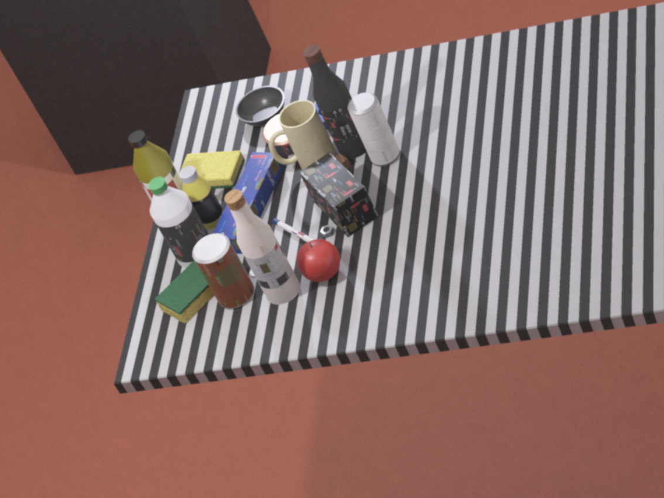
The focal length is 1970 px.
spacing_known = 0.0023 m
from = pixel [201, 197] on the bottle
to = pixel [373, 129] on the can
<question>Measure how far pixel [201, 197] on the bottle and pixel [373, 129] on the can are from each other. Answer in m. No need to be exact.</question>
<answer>That 0.0023 m doesn't fit this picture. I'd estimate 0.3 m.</answer>
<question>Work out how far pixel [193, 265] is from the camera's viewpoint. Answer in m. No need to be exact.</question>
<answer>approx. 3.3 m</answer>
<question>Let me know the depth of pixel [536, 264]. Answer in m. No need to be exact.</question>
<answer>approx. 3.1 m</answer>
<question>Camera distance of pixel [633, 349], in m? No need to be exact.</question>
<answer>approx. 4.1 m</answer>
